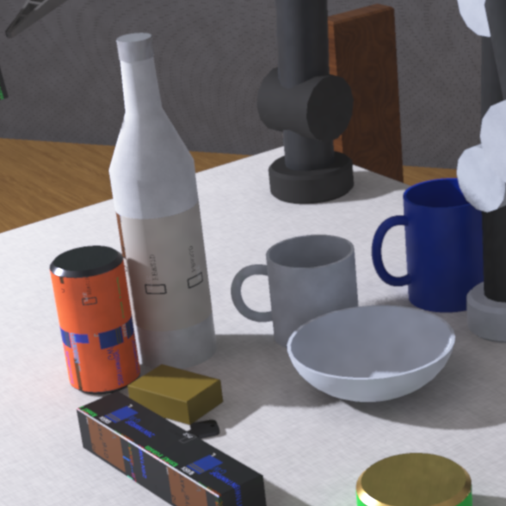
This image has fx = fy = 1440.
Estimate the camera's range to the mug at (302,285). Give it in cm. ~131 centimetres.
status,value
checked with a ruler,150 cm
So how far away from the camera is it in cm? 150 centimetres.
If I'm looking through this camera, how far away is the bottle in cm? ~145.3 centimetres.
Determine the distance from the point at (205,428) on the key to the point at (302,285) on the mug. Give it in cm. ~20.4 centimetres.
